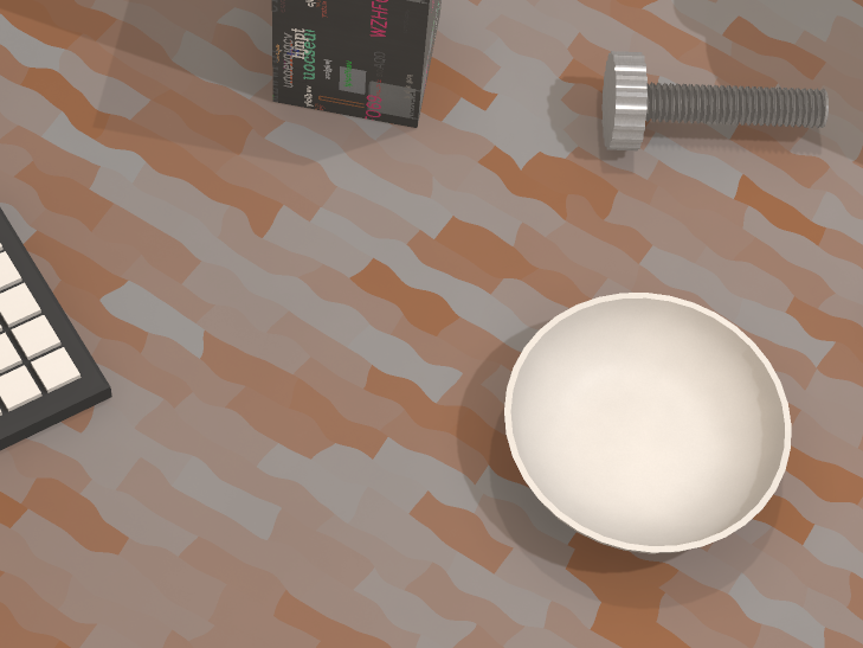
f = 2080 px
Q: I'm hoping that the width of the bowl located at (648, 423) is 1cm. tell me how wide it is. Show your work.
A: Depth: about 94.6 cm
Endpoints: (506, 422), (790, 422)
Apparent span = 790 - 506 = 284 px
True span = depth * apparent span / focal length = 94.6 * 284 / 2080 = 12.9 cm
